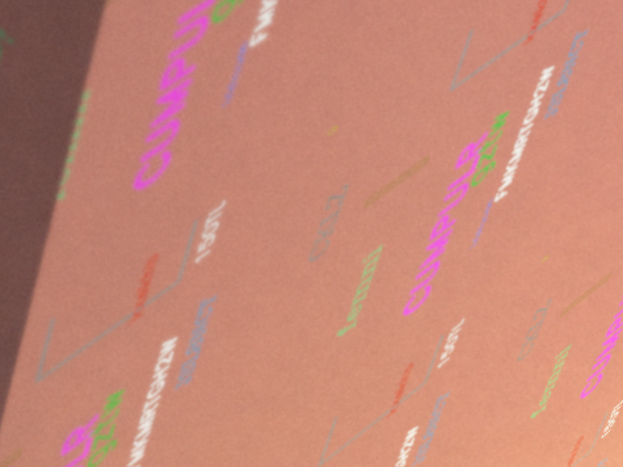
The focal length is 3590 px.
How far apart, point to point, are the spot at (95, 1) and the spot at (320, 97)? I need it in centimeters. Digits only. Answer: 4.9
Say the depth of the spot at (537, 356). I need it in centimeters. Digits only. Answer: 42.1
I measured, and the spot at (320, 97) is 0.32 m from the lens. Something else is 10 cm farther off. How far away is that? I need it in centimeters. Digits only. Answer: 42
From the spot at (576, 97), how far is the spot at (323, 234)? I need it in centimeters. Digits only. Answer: 4.6
